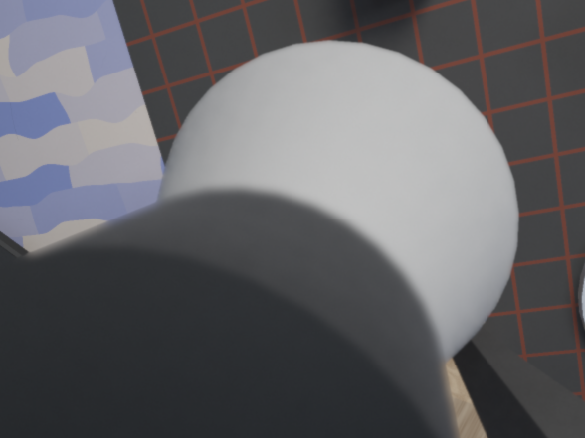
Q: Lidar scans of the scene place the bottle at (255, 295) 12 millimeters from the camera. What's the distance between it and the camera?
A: 12 millimeters
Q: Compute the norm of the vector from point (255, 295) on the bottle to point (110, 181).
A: ~161 millimeters
